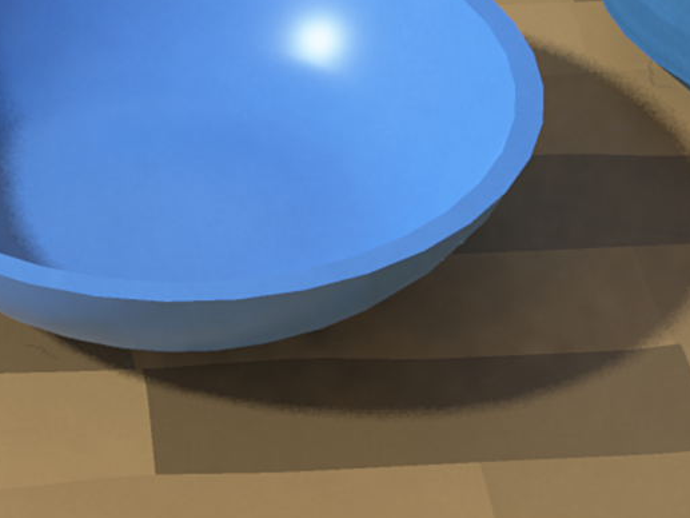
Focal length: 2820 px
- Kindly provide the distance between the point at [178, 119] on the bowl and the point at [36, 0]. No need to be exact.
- About 2 cm, straight-line.
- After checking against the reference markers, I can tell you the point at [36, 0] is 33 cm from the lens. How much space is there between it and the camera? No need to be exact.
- The stated value is 33 cm.
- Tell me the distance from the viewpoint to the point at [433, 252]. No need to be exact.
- The camera is 28 cm from the point at [433, 252].
